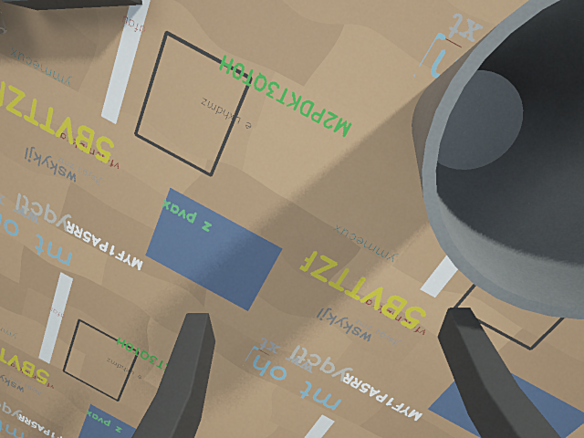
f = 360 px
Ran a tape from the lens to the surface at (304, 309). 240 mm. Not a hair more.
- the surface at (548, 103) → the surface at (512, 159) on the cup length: 29 mm.
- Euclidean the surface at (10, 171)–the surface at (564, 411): 402 mm.
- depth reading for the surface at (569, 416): 230 mm.
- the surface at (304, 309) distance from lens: 240 mm.
